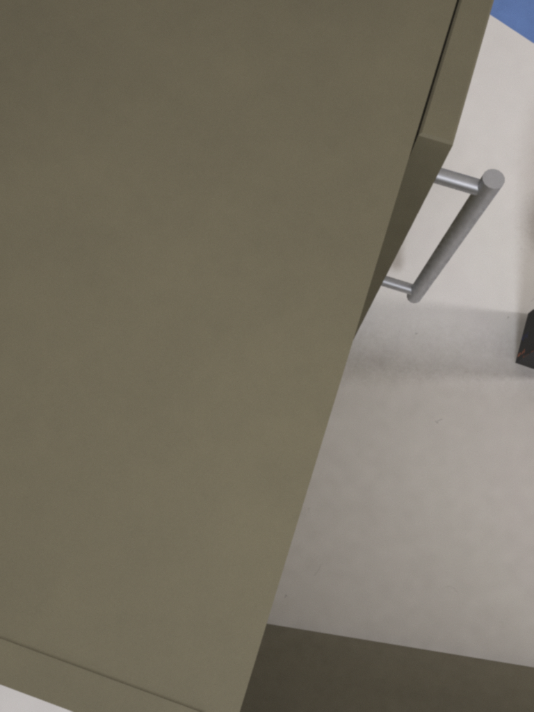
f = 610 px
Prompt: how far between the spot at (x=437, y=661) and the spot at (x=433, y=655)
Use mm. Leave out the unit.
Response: 24

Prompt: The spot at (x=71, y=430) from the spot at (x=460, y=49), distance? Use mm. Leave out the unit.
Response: 214

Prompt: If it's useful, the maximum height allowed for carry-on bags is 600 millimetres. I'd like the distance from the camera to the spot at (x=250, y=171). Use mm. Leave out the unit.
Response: 235

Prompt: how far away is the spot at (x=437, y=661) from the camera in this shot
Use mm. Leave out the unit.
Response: 388

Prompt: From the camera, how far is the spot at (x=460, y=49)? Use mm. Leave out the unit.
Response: 252

